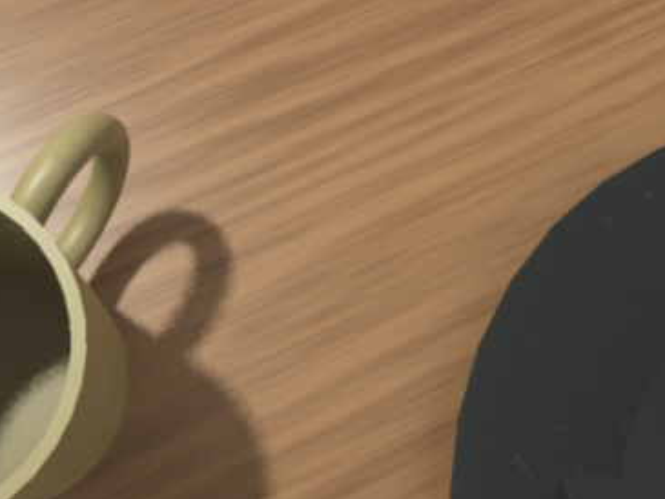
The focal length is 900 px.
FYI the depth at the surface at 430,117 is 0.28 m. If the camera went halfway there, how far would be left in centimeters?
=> It works out to 14 centimetres.
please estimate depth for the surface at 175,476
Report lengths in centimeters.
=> It's 24.7 centimetres away.
